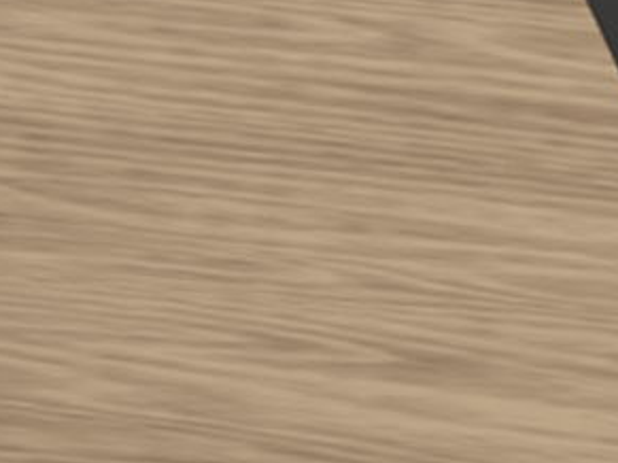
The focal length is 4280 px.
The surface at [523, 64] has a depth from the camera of 1.97 m.
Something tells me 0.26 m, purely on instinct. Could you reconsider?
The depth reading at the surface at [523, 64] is 1.97 m.
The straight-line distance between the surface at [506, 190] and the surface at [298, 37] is 0.12 m.
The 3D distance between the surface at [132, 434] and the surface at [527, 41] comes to 0.27 m.
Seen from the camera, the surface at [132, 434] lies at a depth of 1.87 m.
